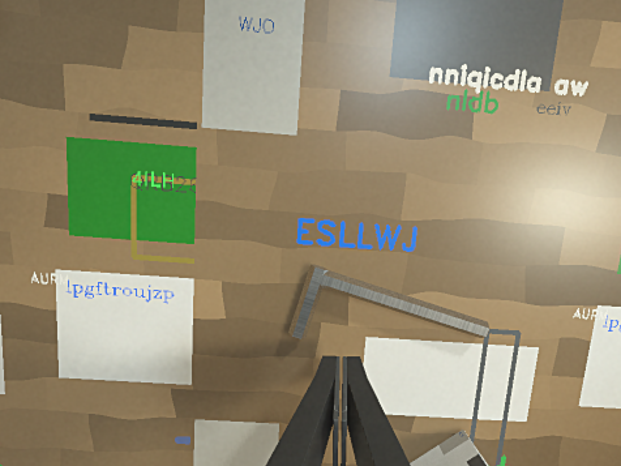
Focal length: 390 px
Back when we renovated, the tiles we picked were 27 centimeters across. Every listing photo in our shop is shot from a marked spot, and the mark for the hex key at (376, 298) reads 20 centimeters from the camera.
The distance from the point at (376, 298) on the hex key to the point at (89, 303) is 15 centimeters.
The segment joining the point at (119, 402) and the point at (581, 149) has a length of 29 centimeters.
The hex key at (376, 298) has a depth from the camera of 20 centimeters.
